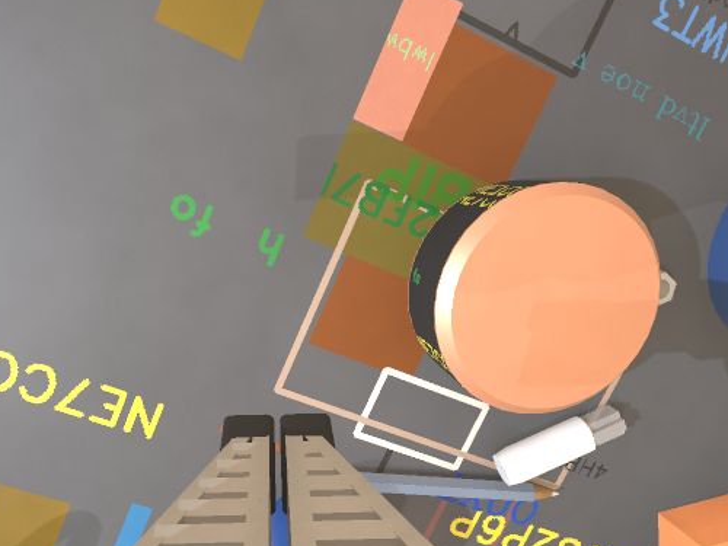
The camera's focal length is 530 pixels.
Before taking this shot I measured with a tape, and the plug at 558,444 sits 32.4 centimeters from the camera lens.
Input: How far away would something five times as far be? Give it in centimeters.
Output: 162 centimeters.
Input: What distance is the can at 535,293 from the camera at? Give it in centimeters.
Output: 26.3 centimeters.
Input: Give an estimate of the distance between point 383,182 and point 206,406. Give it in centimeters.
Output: 15.3 centimeters.
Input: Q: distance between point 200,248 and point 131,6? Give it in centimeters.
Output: 11.6 centimeters.
